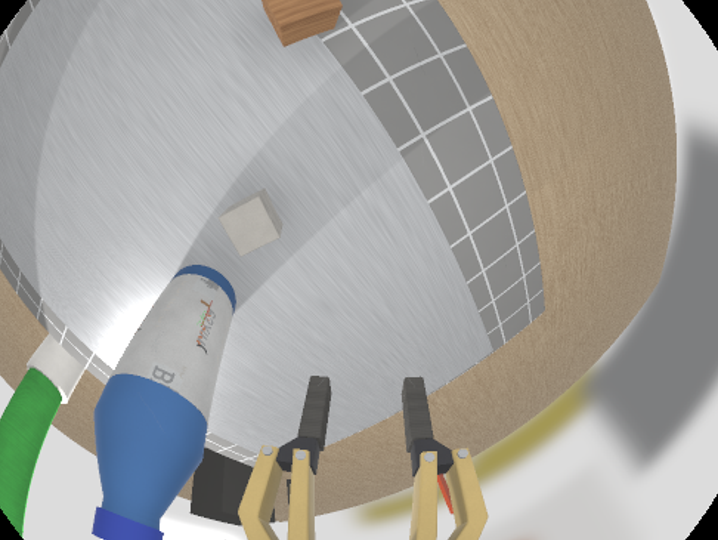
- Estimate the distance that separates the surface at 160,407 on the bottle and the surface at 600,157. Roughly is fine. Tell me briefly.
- Around 2.26 m, point to point.
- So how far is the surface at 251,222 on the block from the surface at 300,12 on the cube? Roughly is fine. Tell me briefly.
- roughly 0.12 m
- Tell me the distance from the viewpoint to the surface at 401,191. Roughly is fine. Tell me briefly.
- About 0.18 m from the camera.
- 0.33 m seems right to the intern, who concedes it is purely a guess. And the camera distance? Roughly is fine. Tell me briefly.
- 0.18 m from the camera.
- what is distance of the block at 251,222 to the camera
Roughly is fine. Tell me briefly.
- Approximately 0.14 m.
